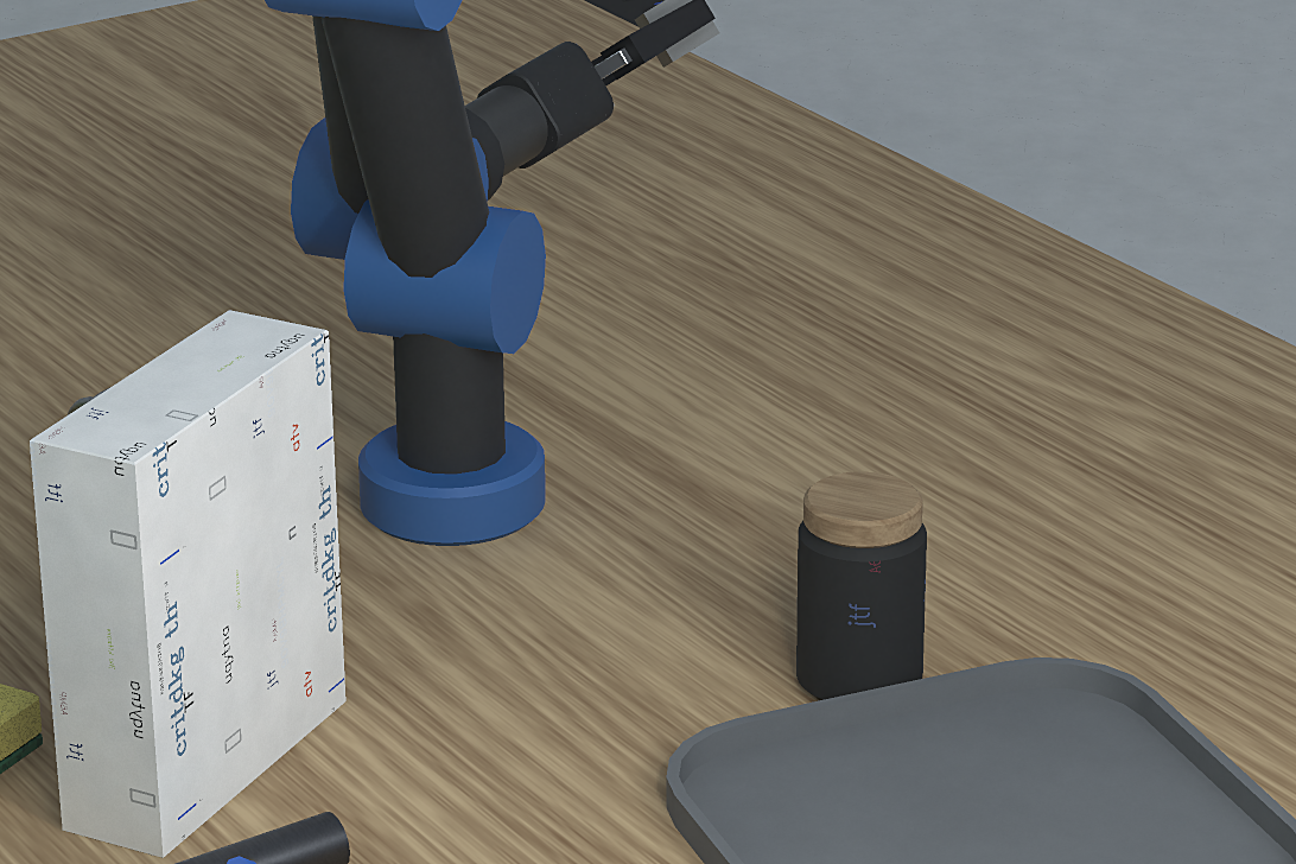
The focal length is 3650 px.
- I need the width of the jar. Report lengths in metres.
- 0.06 metres.
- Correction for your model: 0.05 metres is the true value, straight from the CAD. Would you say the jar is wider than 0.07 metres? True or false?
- False.
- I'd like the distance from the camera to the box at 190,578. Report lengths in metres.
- 1.33 metres.
